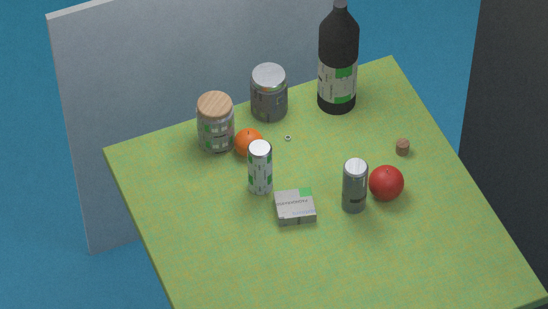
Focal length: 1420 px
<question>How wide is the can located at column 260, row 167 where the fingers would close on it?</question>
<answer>It measures about 5cm.</answer>
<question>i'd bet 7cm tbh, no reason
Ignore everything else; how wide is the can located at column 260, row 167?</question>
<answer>5cm</answer>
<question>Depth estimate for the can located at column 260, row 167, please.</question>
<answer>It's about 299cm away.</answer>
